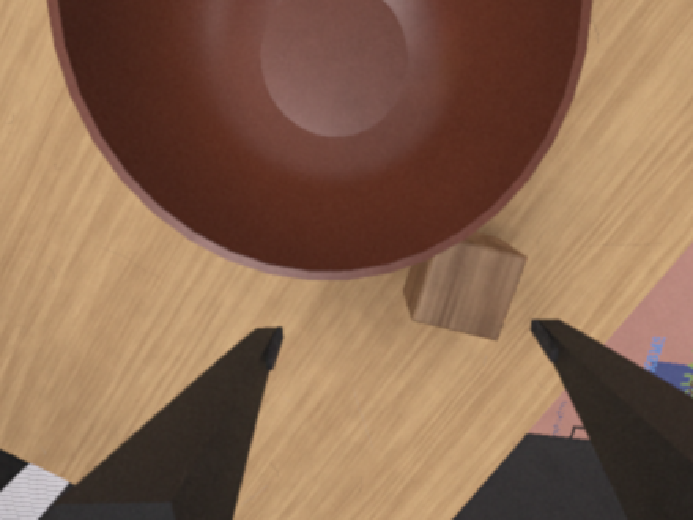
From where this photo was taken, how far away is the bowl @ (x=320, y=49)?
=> 170 millimeters.
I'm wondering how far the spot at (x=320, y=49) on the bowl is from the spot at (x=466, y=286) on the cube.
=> 112 millimeters.
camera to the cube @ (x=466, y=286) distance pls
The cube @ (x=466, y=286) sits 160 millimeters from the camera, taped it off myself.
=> 160 millimeters.
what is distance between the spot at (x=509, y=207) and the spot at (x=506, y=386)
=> 91 millimeters.
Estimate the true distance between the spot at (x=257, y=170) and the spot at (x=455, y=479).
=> 188 millimeters.
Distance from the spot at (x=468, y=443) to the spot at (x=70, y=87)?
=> 225 millimeters.
